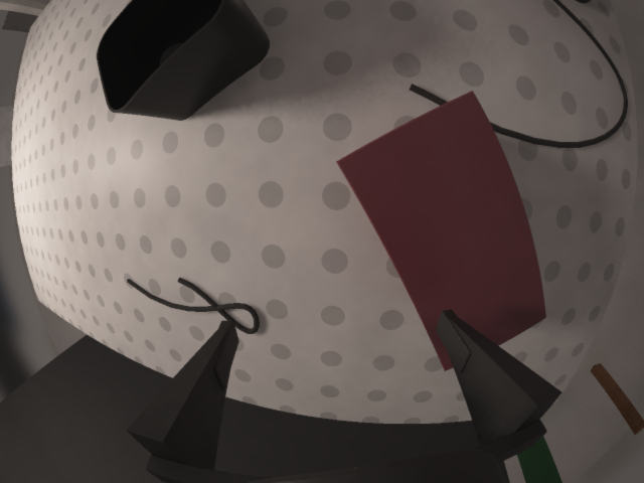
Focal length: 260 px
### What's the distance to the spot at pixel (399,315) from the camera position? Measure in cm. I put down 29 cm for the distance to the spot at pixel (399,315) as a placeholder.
23.9 cm

